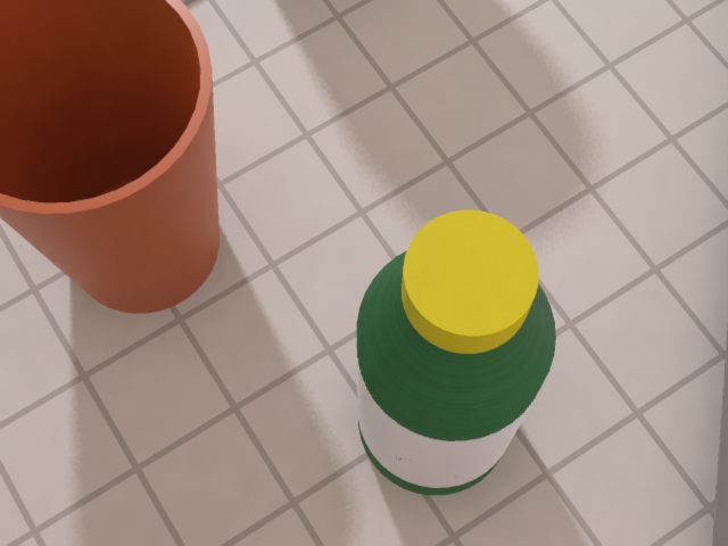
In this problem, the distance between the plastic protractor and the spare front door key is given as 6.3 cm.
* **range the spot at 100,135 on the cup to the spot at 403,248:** 11.2 cm.
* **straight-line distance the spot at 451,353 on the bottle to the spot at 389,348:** 1.9 cm.
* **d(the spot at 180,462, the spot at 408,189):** 12.7 cm.
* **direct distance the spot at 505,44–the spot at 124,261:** 18.2 cm.
